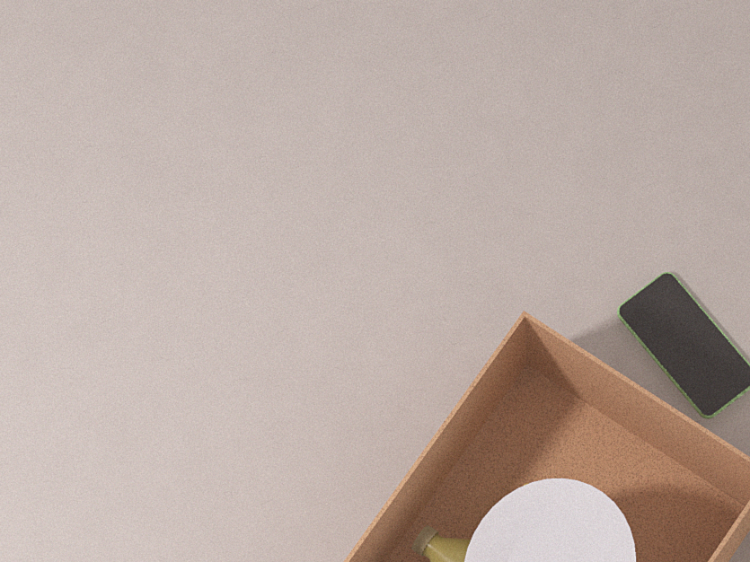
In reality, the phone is 0.08 metres wide.
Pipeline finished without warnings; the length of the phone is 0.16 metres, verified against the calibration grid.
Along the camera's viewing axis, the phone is 2.91 metres out.
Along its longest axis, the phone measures 0.16 metres.
